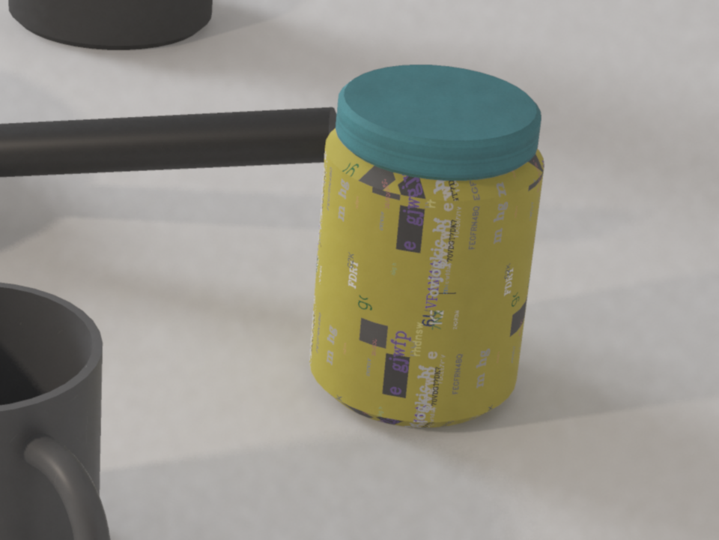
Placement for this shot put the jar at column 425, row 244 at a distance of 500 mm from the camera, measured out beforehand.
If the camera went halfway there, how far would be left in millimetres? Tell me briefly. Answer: That would be 250 mm.
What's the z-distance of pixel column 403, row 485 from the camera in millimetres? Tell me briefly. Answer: It's 505 mm away.
